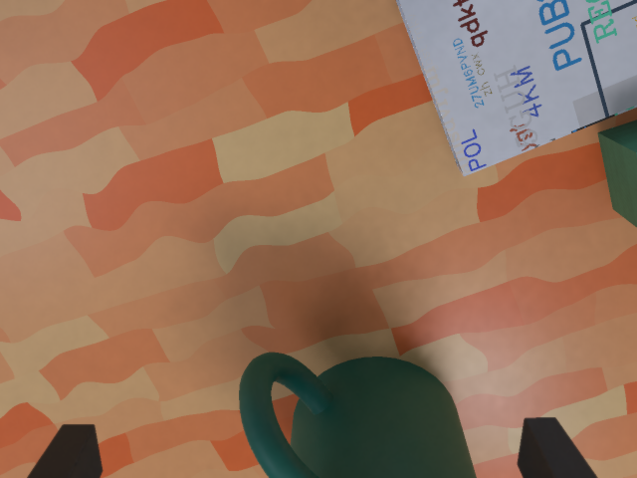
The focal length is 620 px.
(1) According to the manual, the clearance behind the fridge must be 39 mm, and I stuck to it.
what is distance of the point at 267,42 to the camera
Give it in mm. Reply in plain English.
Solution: The distance between the lens and the point at 267,42 is 196 mm.
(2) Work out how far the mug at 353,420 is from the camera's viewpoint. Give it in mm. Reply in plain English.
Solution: The range from the camera to the mug at 353,420 is 204 mm.
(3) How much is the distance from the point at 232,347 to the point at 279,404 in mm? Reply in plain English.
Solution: As the crow flies, the point at 232,347 to the point at 279,404 is 32 mm.
